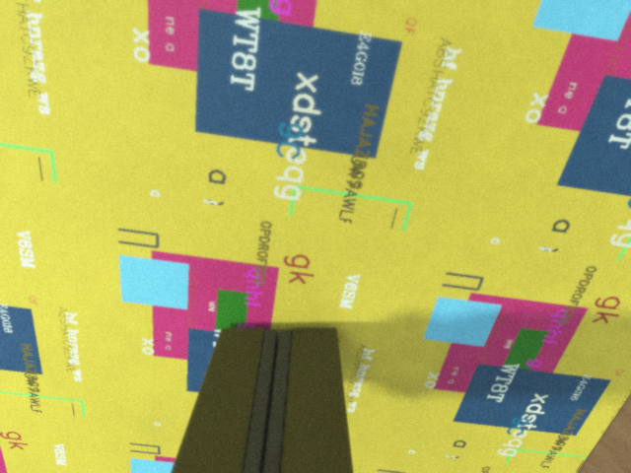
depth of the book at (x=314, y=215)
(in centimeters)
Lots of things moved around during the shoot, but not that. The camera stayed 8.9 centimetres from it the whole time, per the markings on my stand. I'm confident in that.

8.9

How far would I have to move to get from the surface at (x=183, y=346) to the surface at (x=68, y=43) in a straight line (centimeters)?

5.9

